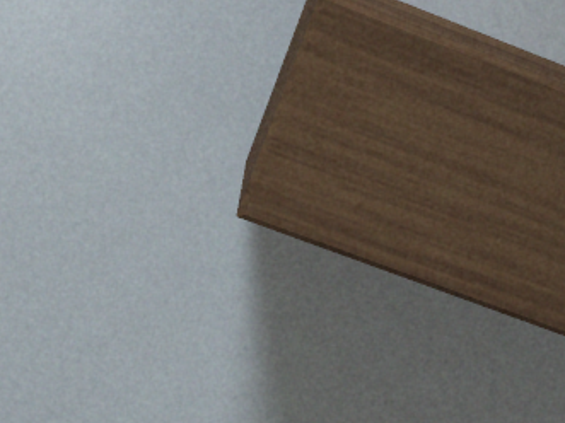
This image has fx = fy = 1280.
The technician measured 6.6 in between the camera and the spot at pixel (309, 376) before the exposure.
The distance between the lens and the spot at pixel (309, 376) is 6.6 in.
